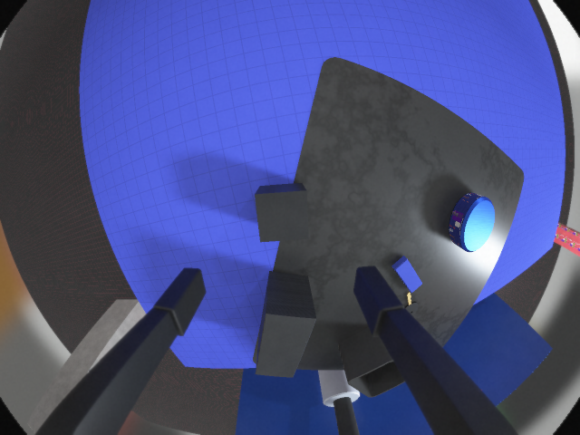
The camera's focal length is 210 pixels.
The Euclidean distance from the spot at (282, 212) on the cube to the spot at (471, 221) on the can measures 10 inches.
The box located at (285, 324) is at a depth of 7.4 inches.
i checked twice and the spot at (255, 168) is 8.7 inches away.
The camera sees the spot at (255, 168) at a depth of 8.7 inches.
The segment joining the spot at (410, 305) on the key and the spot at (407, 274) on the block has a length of 3.2 inches.
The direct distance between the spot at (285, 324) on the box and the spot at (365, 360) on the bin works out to 6.7 inches.
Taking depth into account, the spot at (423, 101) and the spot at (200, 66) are 10.6 inches apart.
